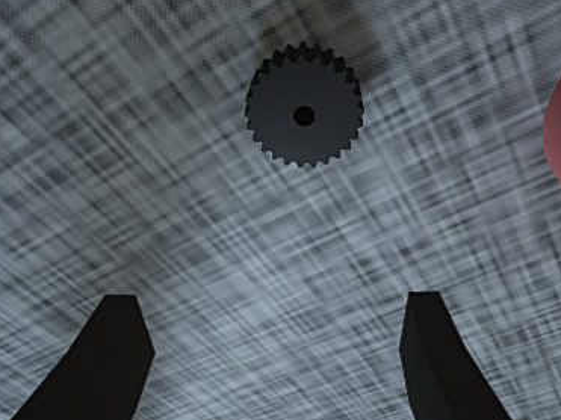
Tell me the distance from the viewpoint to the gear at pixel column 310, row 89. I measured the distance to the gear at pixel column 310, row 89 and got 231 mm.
231 mm

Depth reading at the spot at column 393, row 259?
about 329 mm

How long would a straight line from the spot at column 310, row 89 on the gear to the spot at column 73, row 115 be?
about 148 mm

